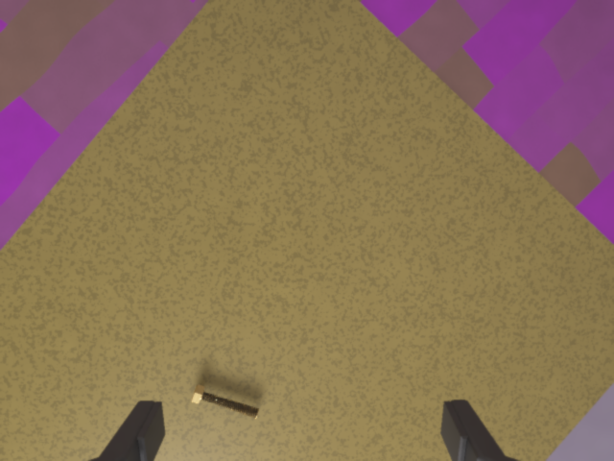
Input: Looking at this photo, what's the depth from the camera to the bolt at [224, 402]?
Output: Approx. 9.1 in
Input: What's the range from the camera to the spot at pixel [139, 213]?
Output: Approx. 8.8 in
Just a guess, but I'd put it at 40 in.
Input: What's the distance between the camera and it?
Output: Approx. 8.8 in
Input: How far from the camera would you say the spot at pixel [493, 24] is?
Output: Approx. 9.1 in
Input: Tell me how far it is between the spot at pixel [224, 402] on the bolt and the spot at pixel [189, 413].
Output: Approx. 1 in
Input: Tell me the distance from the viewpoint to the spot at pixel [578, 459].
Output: Approx. 22.9 in
